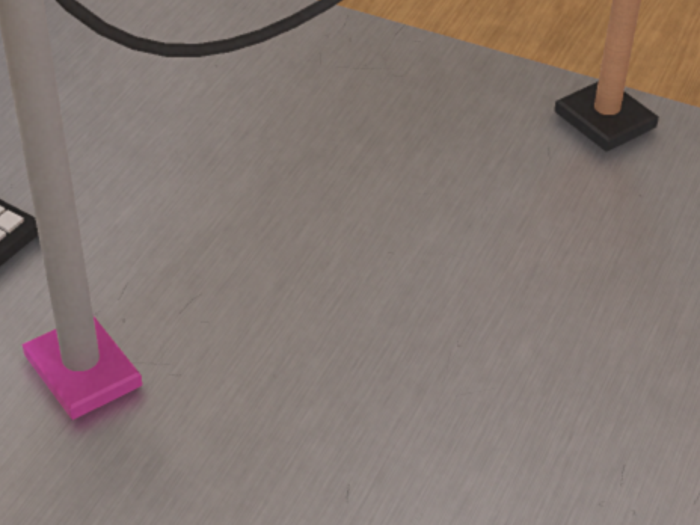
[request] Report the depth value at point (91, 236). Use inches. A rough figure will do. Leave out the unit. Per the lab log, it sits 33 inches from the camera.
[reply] 33
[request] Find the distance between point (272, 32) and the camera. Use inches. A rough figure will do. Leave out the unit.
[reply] 27
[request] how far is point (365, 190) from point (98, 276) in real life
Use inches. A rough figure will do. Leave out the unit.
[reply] 7
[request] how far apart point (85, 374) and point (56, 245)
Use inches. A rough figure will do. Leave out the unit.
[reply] 4
